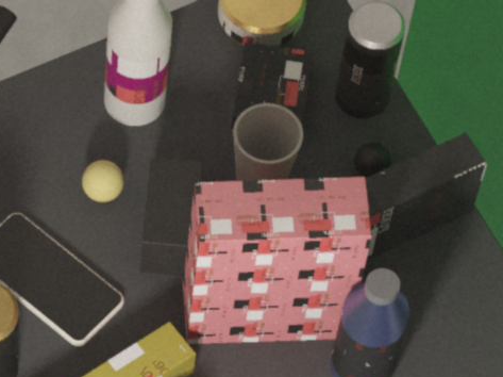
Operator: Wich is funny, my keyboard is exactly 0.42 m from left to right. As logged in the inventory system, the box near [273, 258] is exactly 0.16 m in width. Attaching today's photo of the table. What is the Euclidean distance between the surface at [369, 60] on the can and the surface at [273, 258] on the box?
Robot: 0.27 m
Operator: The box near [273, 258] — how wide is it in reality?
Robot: 0.16 m
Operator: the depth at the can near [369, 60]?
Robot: 2.66 m
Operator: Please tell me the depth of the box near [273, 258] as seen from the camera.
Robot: 2.51 m
